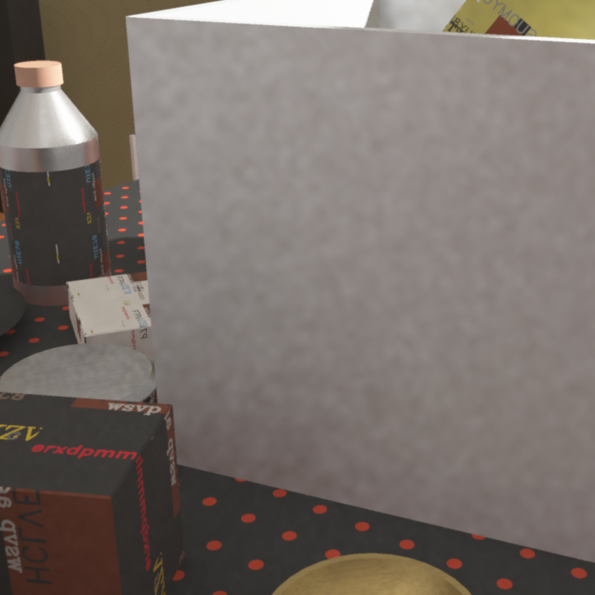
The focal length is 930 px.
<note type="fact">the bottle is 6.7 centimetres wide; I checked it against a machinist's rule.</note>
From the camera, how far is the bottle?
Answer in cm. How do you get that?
Real size ≈ 6.7 cm, as given
Edges: (0, 188), (101, 177)
Apparent size = √((101 − 0)² + (188 − 177)²) = 102 px
Distance = focal length × real size / apparent size = 930 × 6.7 / 102 = 61.1 cm
